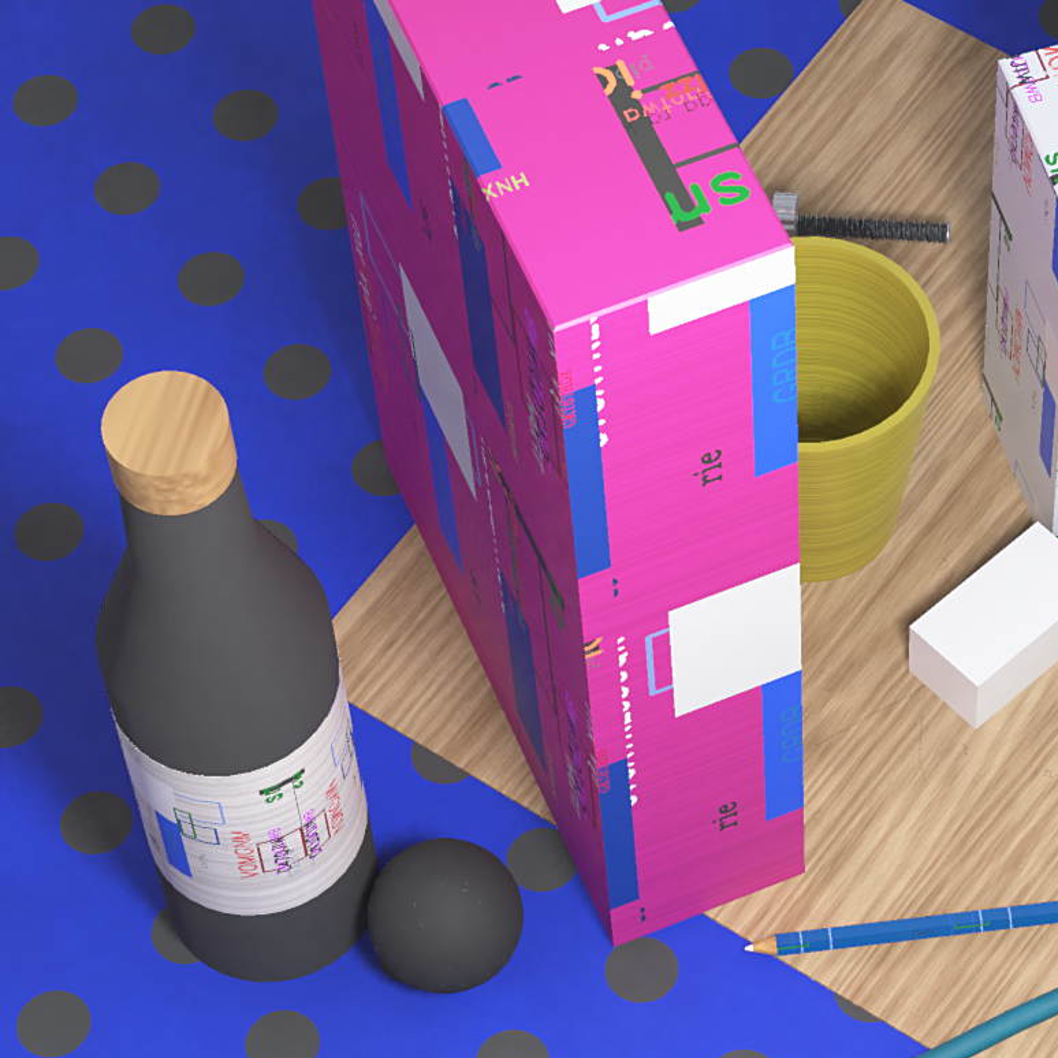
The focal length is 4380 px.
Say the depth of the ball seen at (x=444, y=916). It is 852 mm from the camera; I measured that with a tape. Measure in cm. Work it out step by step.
Depth ~ 85.2 cm, as given
Answer: 85.2 cm
